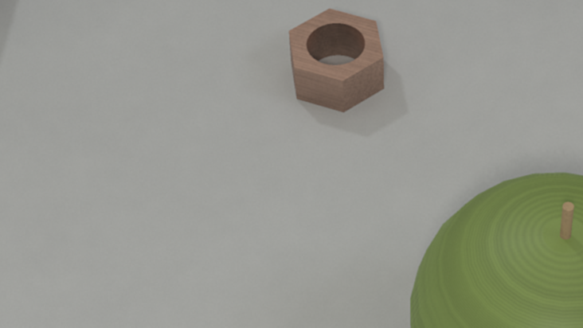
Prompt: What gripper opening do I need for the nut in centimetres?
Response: That'd be about 2.6 centimetres.

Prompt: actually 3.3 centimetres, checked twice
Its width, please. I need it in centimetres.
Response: According to the information above, 3.3 centimetres.

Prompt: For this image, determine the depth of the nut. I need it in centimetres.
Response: That's 64.5 centimetres.

